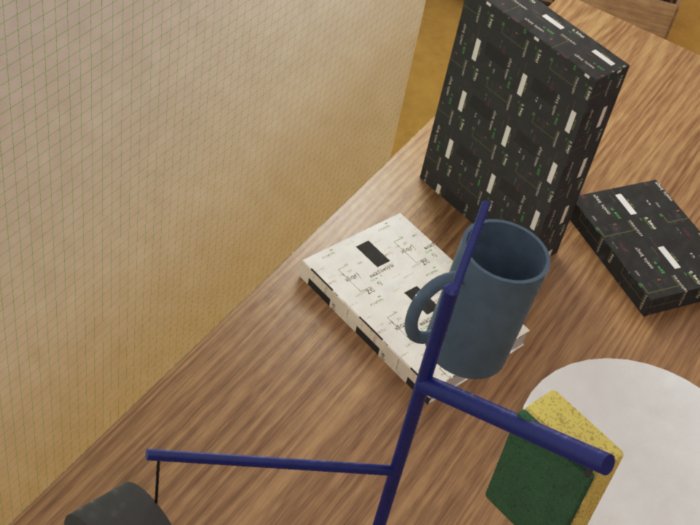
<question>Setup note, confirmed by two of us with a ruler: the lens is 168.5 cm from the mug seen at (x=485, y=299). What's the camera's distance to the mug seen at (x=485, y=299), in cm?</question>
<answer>It's 168.5 cm away.</answer>
